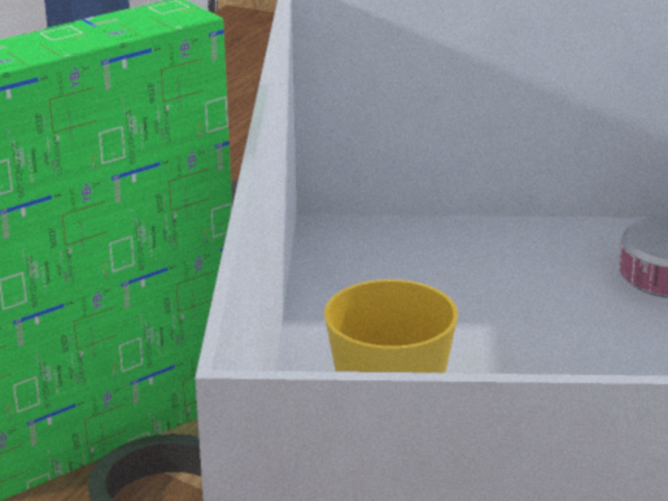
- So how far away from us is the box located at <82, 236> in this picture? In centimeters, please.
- The camera is 94.1 cm from the box located at <82, 236>.
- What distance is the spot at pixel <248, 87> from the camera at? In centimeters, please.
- Looks like 160.2 cm.
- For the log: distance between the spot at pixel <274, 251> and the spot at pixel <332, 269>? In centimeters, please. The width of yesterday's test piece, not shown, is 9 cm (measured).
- About 16.4 cm apart.
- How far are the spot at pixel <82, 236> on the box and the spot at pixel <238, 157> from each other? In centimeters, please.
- approx 51.7 cm
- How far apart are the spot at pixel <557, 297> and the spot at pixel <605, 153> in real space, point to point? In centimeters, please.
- About 16.4 cm apart.
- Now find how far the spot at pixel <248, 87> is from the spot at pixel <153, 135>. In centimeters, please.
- approx 66.6 cm
